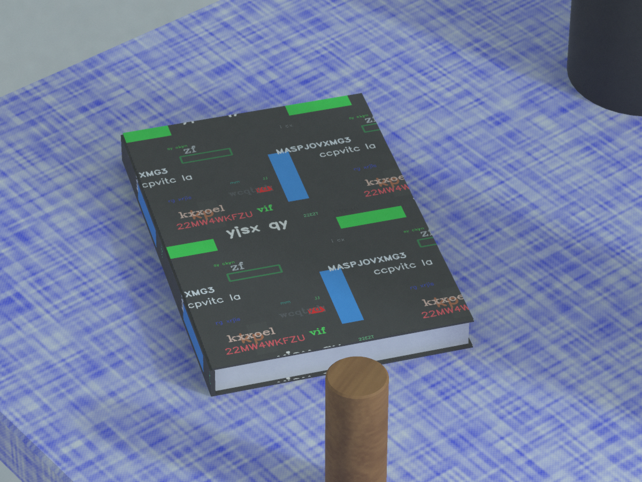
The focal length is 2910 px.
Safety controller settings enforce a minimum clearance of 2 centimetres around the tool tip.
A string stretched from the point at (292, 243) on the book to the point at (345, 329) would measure 6 centimetres.
